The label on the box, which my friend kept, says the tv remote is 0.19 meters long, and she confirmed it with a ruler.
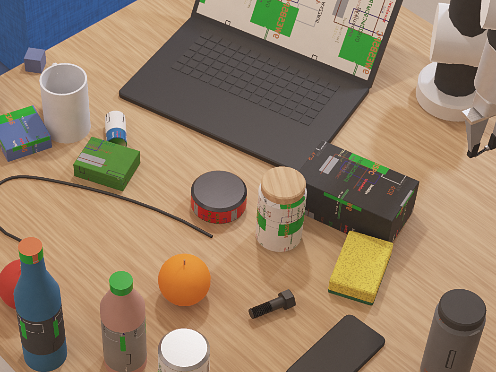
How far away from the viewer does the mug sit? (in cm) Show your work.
Actual span ≈ 12.7 cm
Edges: (62, 63), (68, 143)
Span in the image = √((68 − 62)² + (143 − 63)²) = 80 px
Focal length ≈ 1200 px
Distance = focal length × actual span ÷ span in the image = 1200 × 12.7 ÷ 80 = 190.5 cm
